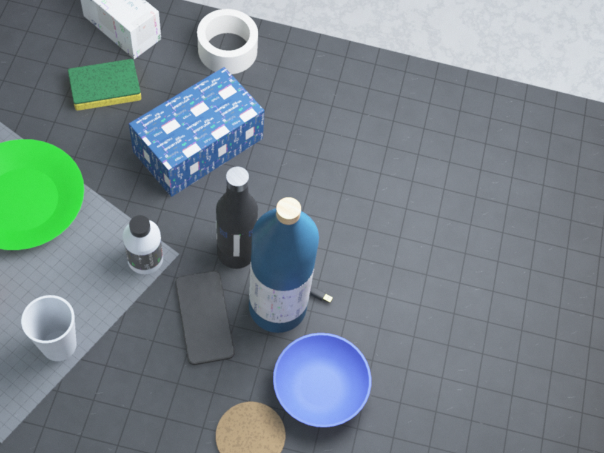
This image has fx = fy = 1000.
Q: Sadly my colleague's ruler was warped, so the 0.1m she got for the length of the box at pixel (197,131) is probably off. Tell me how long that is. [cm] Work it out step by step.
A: Depth ≈ 157.9 cm
Opposite edges: (144, 164), (250, 96)
Size in the image = sqrt((250 - 144)^2 + (164 - 96)^2) = 126 px
Actual size = depth * size in the image / focal length = 157.9 * 126 / 1000 = 19.9 cm
